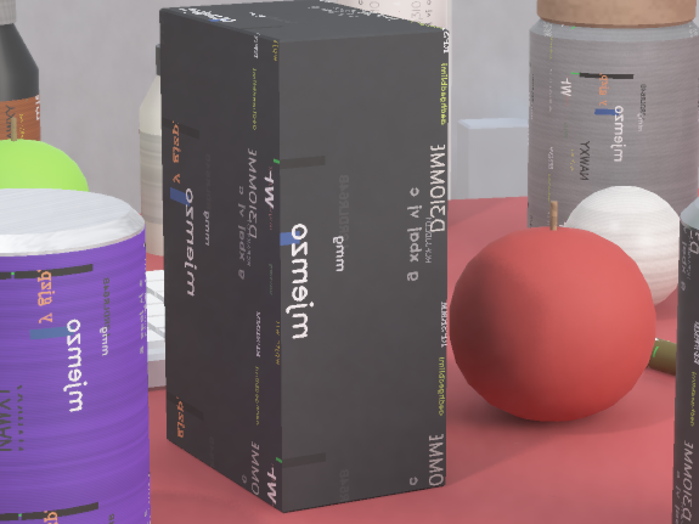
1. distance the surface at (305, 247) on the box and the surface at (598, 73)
about 34.2 centimetres
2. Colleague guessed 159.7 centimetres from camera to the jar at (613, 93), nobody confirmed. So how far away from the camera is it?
about 108.2 centimetres
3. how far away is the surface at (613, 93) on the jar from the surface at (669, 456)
about 27.5 centimetres
